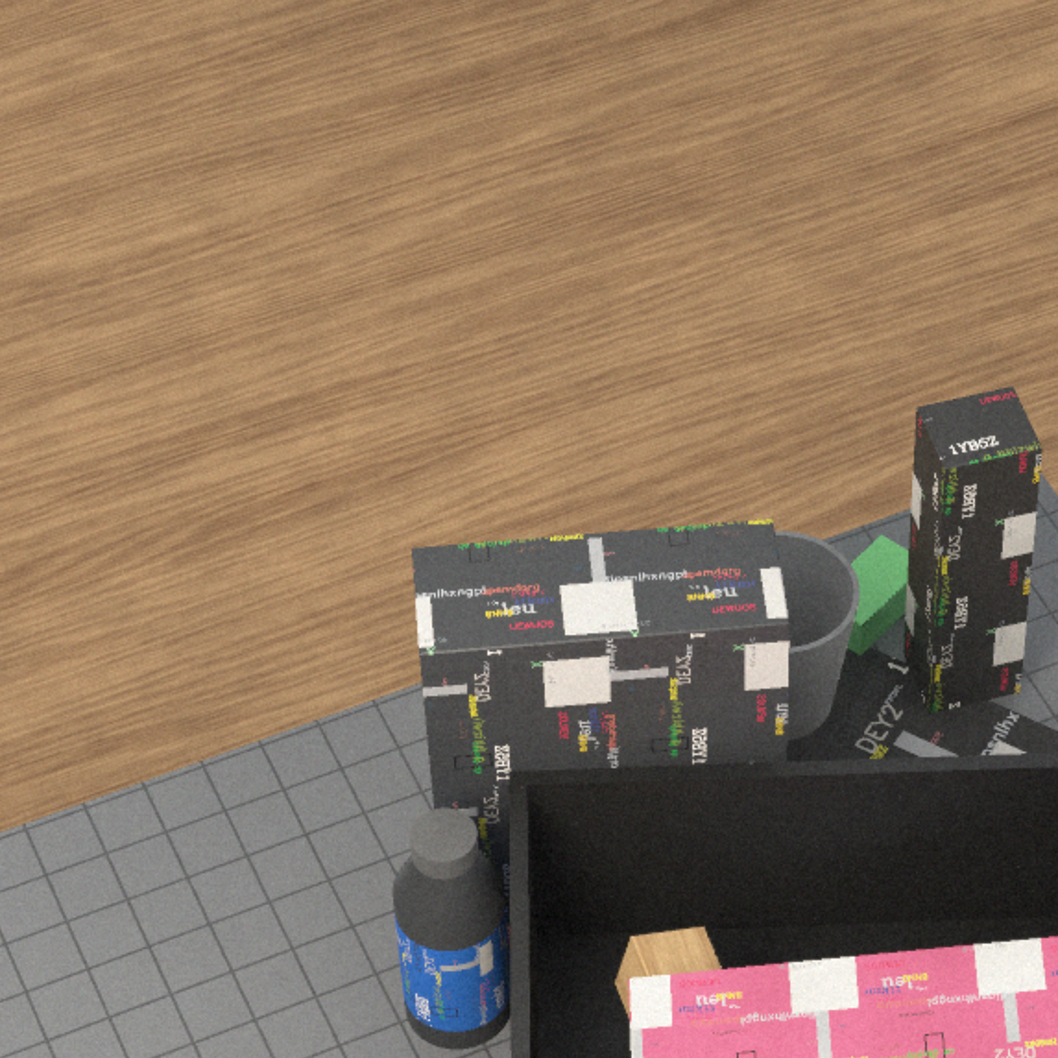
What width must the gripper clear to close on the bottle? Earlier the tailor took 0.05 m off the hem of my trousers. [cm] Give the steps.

Depth ~ 174.2 cm
Edges: (397, 932), (506, 924)
Apparent span = sqrt((506 - 397)**2 + (932 - 924)**2) = 109 px
Focal length ~ 3870 px
Physical span = depth * apparent span / focal length = 174.2 * 109 / 3870 = 4.9 cm
